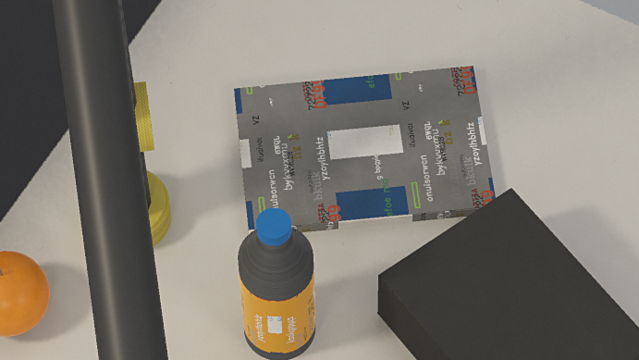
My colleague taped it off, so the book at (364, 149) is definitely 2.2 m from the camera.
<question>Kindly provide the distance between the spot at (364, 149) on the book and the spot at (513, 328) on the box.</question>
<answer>~0.27 m</answer>
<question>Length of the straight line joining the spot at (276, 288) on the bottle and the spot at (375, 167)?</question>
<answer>~0.25 m</answer>
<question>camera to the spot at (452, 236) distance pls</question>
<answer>~2.08 m</answer>
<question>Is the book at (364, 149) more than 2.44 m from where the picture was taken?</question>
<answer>no</answer>
